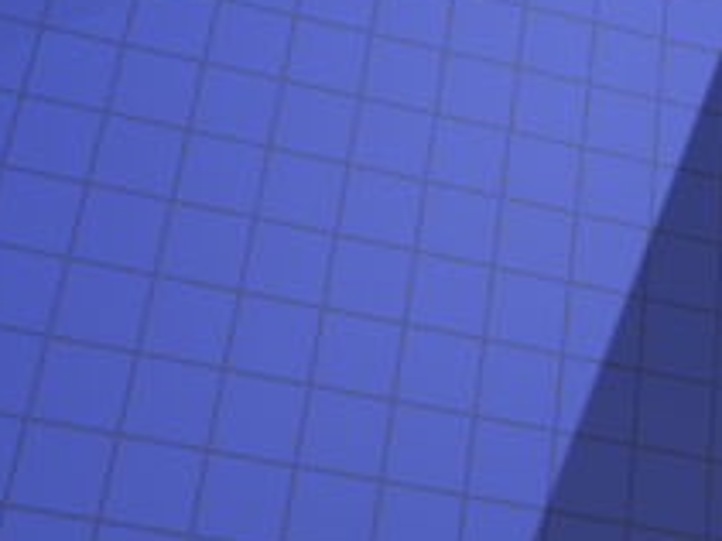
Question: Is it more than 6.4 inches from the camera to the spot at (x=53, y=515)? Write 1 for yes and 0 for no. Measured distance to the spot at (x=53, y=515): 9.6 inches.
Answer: 1

